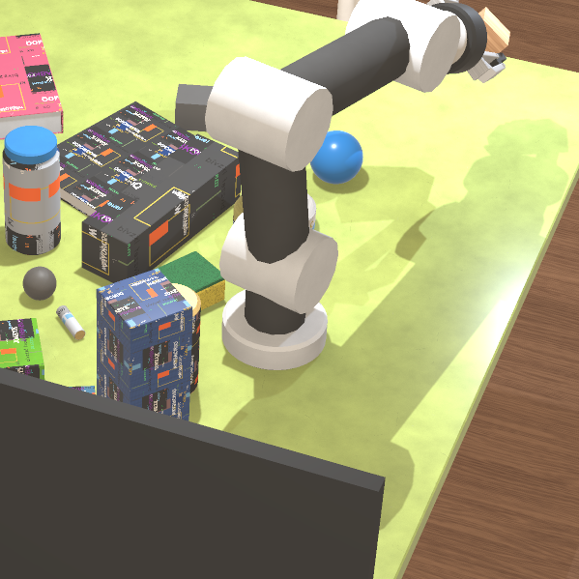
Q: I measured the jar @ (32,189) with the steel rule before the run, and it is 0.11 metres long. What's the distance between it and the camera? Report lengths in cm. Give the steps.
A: Physical size = 11.0 cm, as given
Endpoints: (30, 126), (32, 254)
Apparent size = √((32 − 30)² + (254 − 126)²) = 128 px
Focal length ≈ 2170 px
Distance = focal length × physical size ÷ apparent size = 2170 × 11.0 ÷ 128 = 186.5 cm
